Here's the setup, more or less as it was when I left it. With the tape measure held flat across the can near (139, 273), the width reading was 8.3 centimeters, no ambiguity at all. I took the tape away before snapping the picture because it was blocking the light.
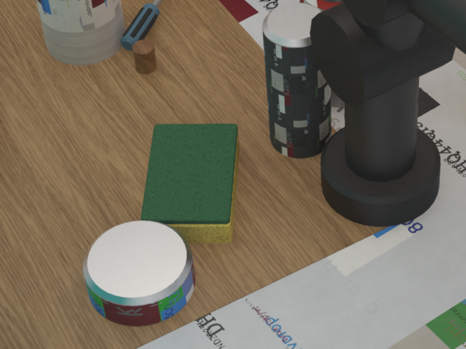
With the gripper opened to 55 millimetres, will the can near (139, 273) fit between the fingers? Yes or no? No.
